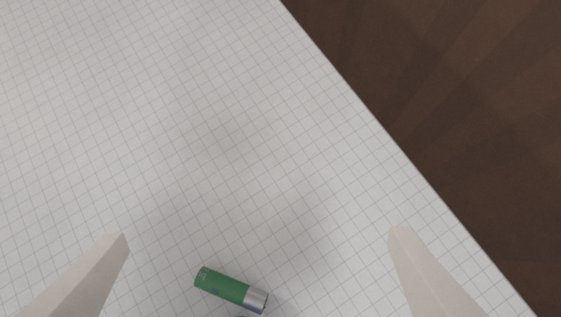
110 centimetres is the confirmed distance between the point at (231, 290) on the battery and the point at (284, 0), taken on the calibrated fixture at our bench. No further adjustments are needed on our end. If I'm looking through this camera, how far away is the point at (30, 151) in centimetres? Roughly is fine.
27
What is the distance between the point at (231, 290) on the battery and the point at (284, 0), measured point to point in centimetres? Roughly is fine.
110
